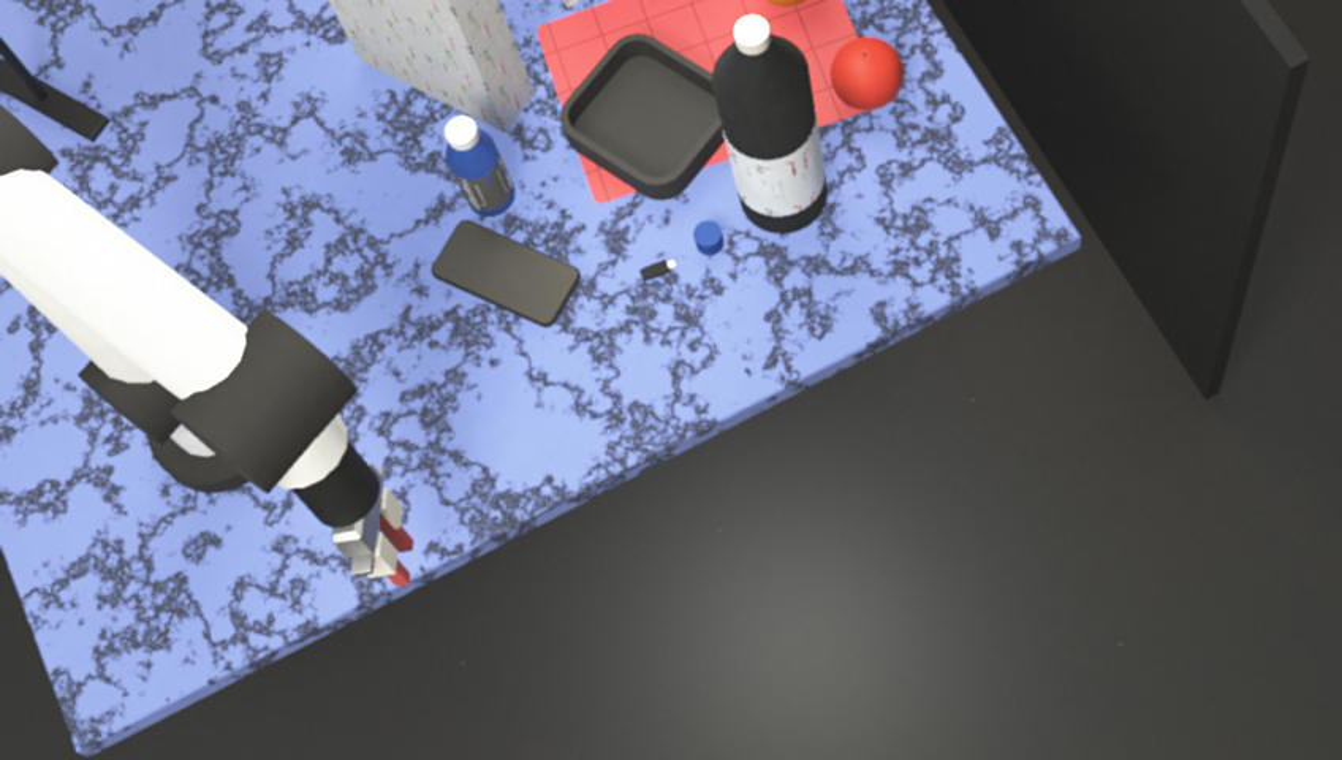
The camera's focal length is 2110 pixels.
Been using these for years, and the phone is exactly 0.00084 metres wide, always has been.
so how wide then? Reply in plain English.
That 0.00084 metres doesn't fit this picture. I'd estimate 0.07 metres.
